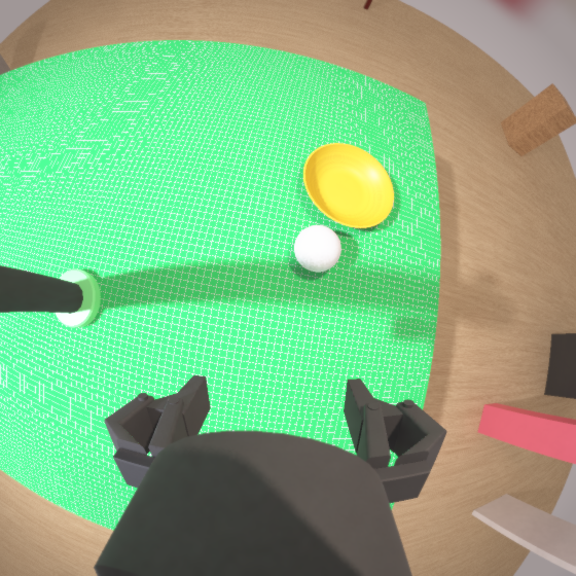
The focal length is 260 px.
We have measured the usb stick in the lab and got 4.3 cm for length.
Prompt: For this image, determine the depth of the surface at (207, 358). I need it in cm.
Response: about 35.5 cm

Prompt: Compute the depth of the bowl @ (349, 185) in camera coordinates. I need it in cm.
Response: about 42.9 cm

